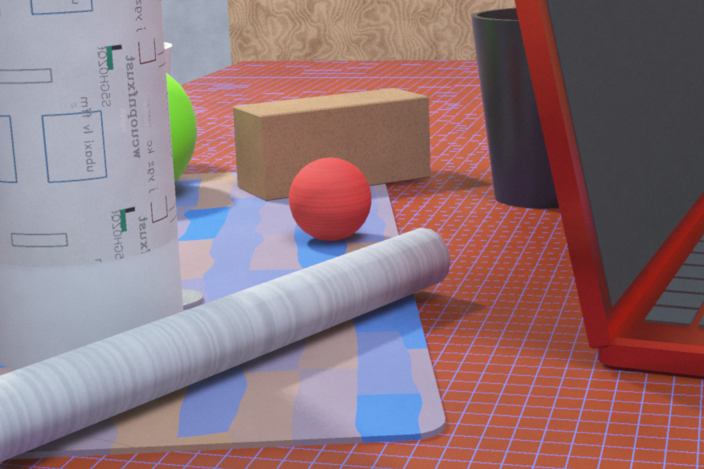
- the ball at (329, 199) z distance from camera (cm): 62.7
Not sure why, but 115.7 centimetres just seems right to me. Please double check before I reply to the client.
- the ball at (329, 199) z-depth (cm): 62.7
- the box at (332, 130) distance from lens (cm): 74.5
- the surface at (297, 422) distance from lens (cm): 43.2
